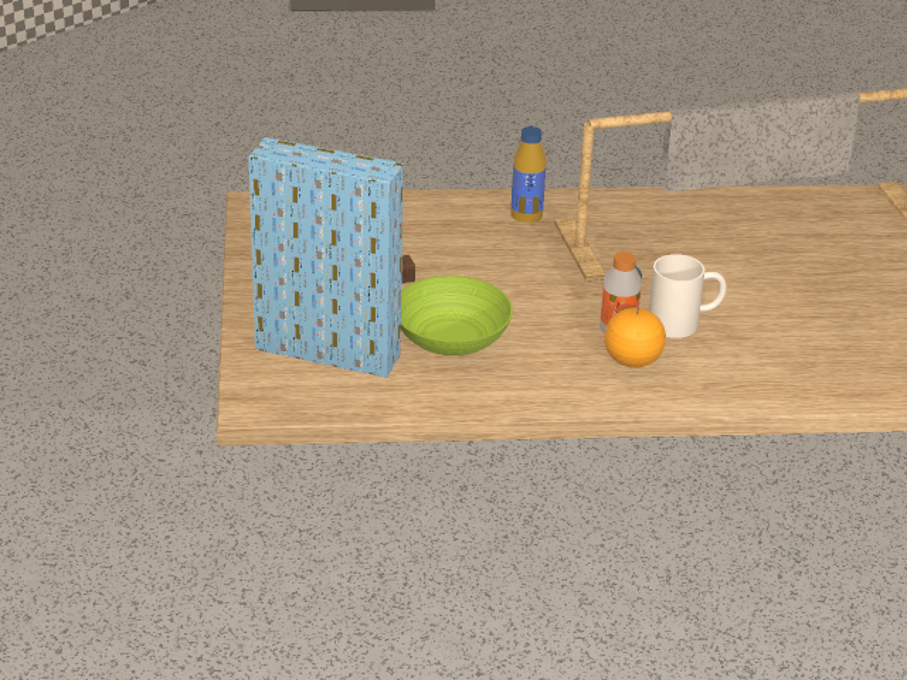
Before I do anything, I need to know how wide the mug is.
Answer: 0.09 m.
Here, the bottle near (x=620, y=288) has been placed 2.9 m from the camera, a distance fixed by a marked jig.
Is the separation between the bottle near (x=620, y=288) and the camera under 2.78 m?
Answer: No.
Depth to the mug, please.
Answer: 2.91 m.
